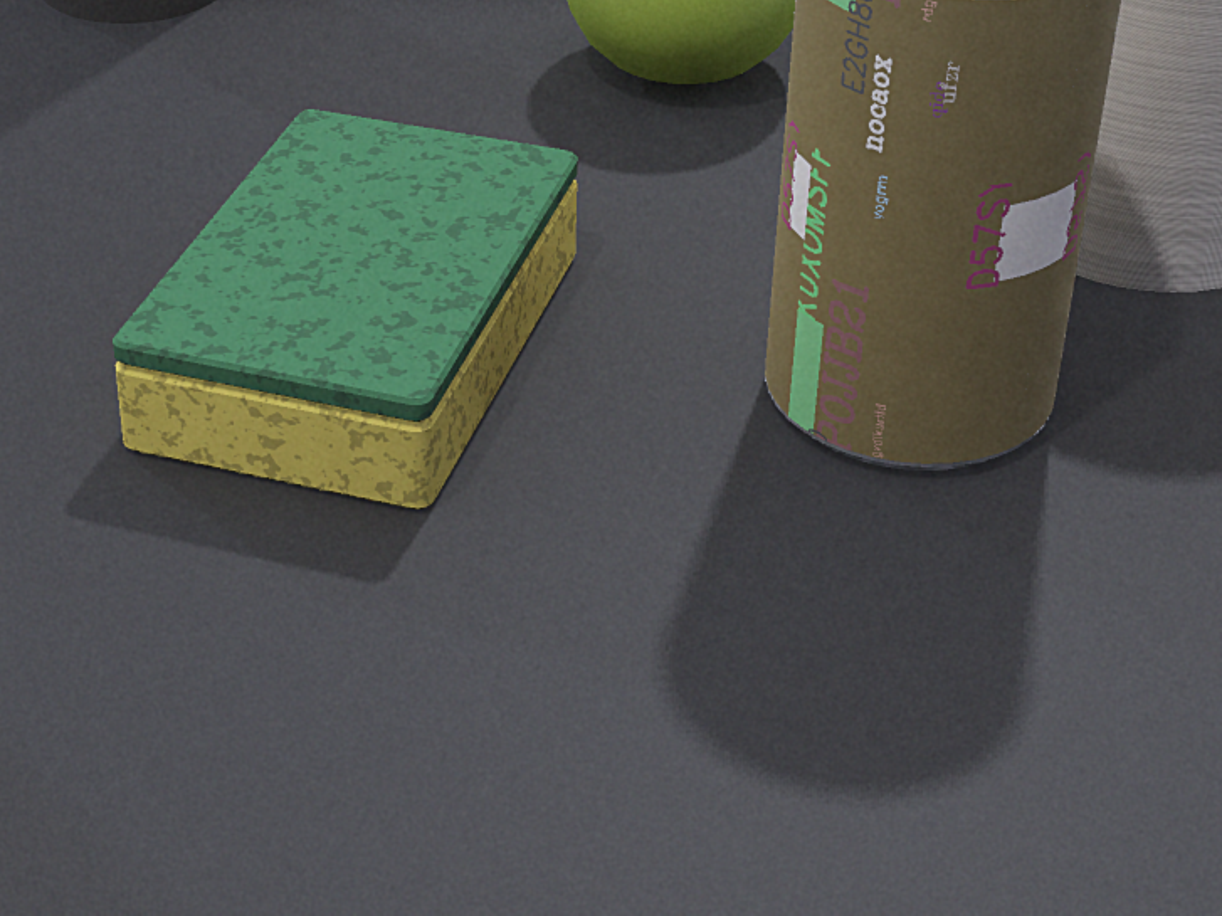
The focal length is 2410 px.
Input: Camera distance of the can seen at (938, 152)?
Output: 48.6 centimeters
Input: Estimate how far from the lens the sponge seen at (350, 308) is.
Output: 53.7 centimeters
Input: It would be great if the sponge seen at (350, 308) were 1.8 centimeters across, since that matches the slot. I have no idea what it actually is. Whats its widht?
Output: 8.5 centimeters
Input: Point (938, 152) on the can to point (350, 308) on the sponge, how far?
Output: 13.4 centimeters
